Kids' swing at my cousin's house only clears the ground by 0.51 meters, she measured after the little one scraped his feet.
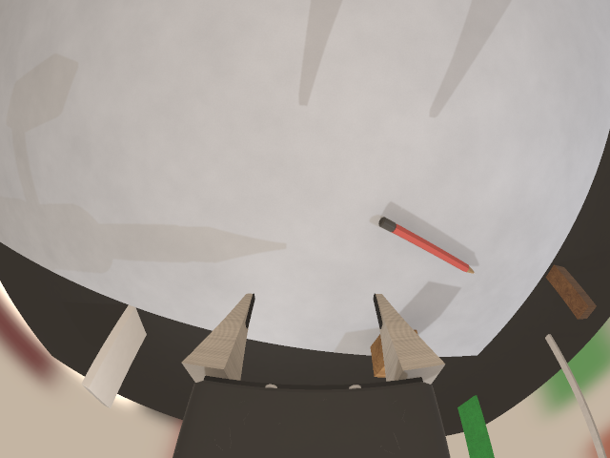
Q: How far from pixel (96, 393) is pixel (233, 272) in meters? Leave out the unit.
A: 1.715
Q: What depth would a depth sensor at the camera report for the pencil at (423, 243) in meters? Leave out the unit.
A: 0.189
